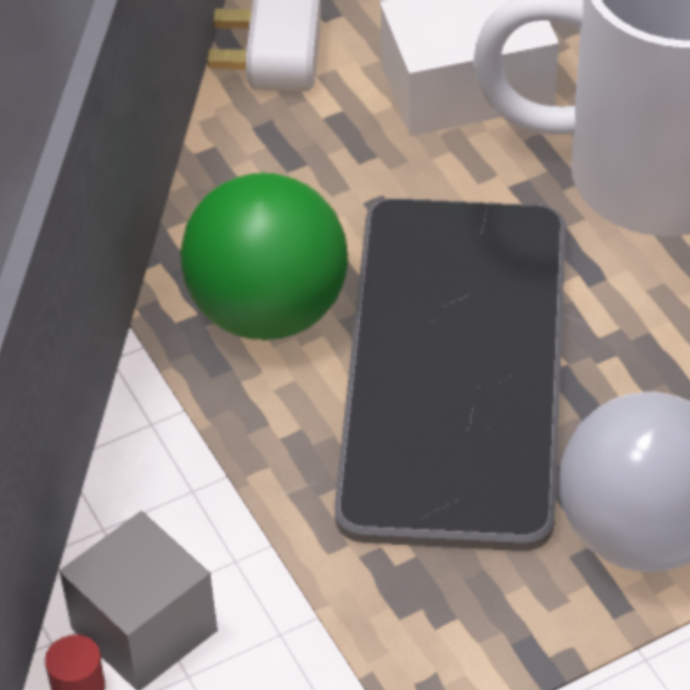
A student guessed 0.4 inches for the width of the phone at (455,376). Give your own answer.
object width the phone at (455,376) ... 2.8 inches
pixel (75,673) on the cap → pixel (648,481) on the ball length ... 7.2 inches
